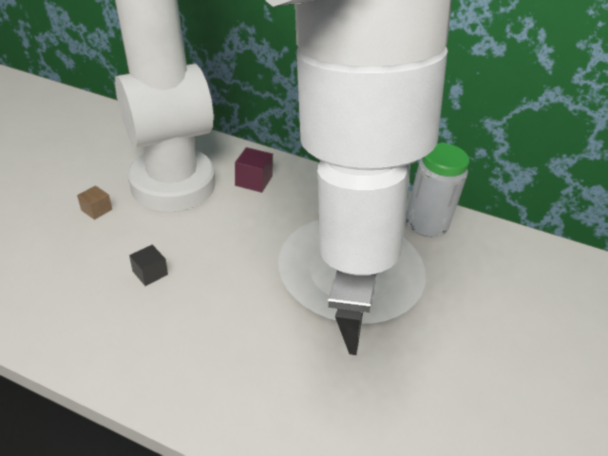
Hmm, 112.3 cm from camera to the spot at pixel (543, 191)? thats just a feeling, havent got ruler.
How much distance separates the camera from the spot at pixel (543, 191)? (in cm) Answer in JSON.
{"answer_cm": 112.9}
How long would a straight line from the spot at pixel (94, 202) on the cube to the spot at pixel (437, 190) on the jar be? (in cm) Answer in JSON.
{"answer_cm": 46}
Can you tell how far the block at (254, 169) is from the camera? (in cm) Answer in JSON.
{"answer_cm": 79.5}
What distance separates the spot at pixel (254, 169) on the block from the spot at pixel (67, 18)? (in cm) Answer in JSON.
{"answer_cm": 89.4}
